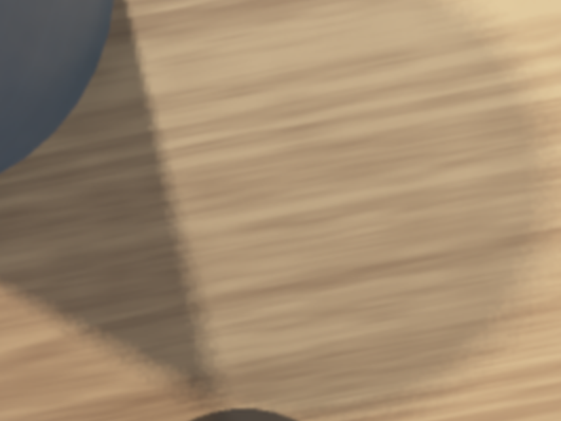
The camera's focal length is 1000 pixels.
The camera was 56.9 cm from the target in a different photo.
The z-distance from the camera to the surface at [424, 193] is 18.1 cm.
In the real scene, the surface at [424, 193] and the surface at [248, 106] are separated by 3.5 cm, point to point.
